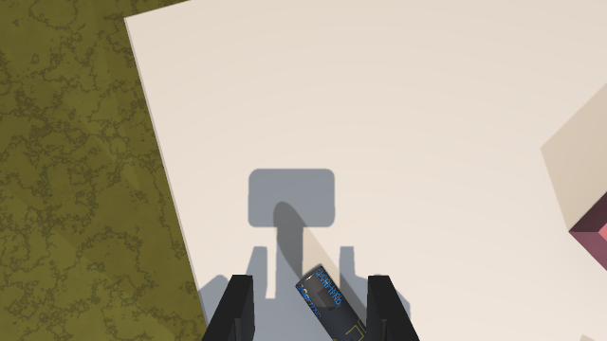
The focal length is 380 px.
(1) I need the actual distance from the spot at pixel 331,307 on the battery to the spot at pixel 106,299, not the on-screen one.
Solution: ~1.07m.
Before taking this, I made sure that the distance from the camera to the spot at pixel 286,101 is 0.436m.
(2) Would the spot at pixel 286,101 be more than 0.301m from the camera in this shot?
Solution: Yes.
